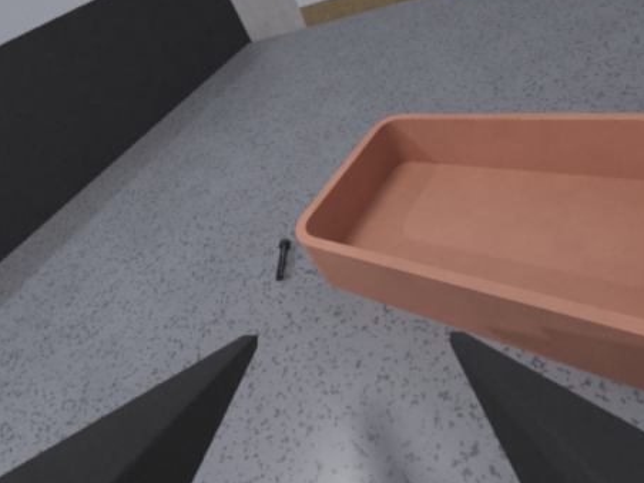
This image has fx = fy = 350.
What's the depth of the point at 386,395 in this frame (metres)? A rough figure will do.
The camera depth at the point at 386,395 is 0.19 metres.
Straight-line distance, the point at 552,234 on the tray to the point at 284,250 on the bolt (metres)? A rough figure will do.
The Euclidean distance from the point at 552,234 on the tray to the point at 284,250 on the bolt measures 0.2 metres.
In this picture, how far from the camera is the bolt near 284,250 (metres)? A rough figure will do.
The distance from the camera to the bolt near 284,250 is 0.29 metres.
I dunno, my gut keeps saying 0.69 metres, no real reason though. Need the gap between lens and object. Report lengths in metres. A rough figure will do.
The bolt near 284,250 sits 0.29 metres from the camera.
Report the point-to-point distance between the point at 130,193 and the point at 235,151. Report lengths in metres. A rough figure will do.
The vector from the point at 130,193 to the point at 235,151 has a length of 0.16 metres.
